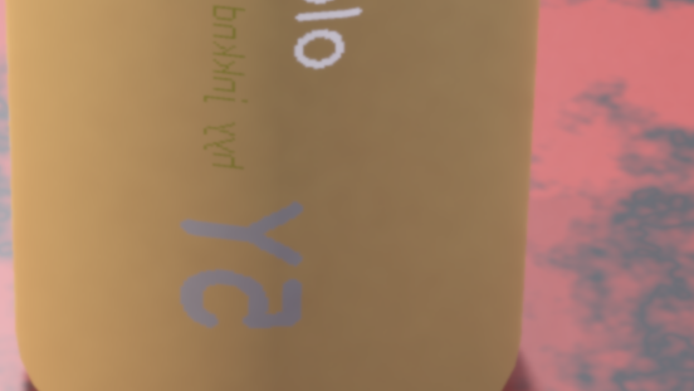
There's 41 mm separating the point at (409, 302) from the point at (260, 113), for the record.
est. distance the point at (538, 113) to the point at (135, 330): 120 mm
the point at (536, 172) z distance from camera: 679 mm
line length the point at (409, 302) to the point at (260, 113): 41 mm
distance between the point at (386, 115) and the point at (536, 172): 111 mm
